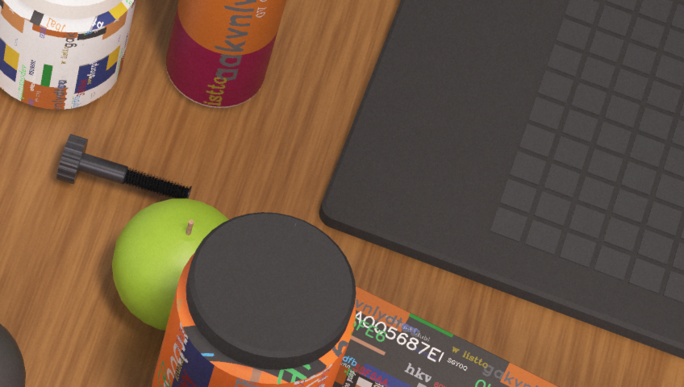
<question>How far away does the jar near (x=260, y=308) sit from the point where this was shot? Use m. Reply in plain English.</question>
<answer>The jar near (x=260, y=308) sits about 1.23 m away.</answer>
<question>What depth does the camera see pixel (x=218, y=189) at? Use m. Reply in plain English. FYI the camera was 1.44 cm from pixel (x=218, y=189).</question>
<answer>That 1.44 cm doesn't fit this picture. I'd estimate 1.44 m.</answer>
